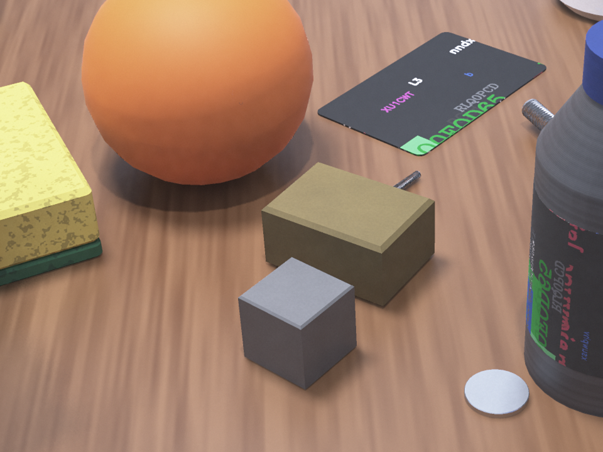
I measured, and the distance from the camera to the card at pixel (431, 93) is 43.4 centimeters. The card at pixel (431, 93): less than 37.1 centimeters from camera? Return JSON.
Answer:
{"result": false}
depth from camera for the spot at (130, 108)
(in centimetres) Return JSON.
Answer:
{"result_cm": 36.4}
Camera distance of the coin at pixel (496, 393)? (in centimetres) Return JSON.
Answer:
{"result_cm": 31.5}
